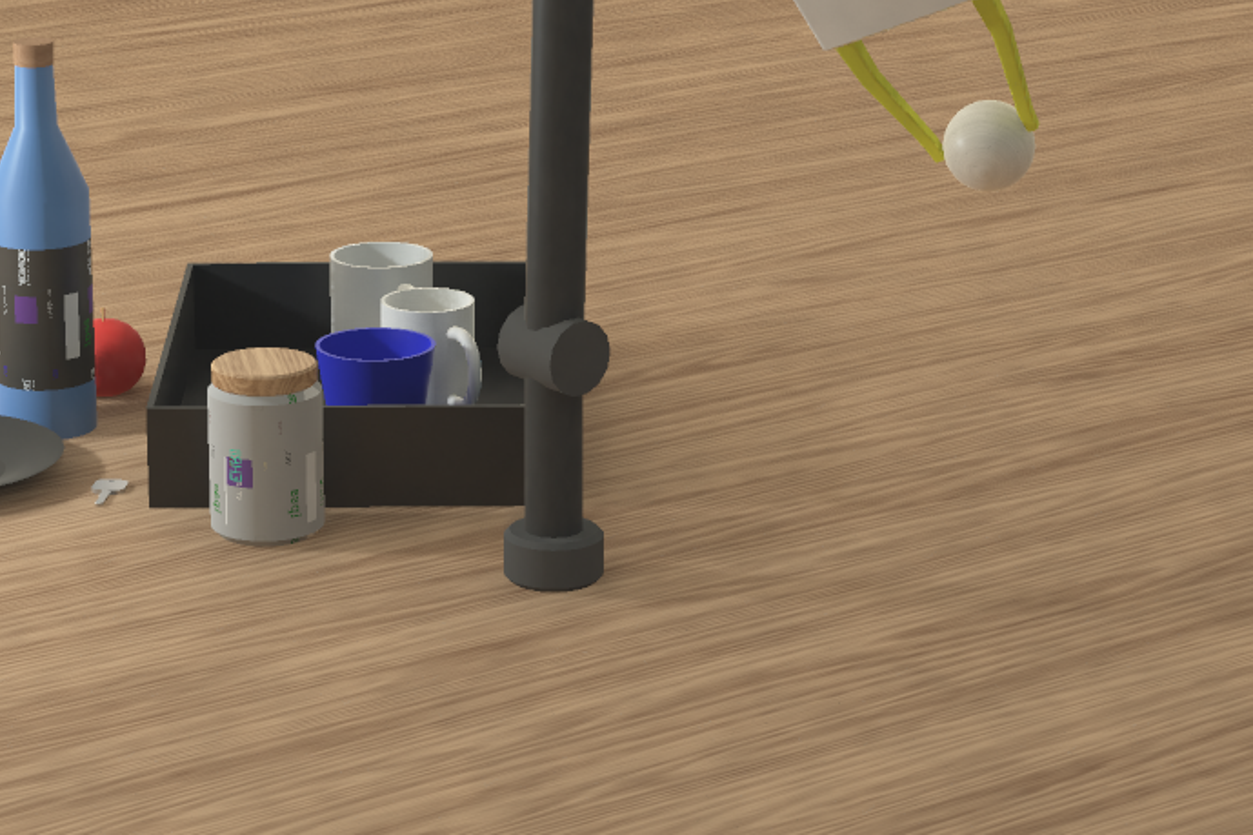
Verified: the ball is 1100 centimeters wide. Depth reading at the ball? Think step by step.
1100 centimeters can't be right, so I'll go by the picture.
Actual size ≈ 6.1 cm
Endpoints: (951, 172), (1021, 123)
Size in the image = sqrt((1021 - 951)^2 + (172 - 123)^2) = 85 px
Focal length ≈ 3730 px
Depth = focal length * actual size / size in the image = 3730 * 6.1 / 85 = 267.7 cm
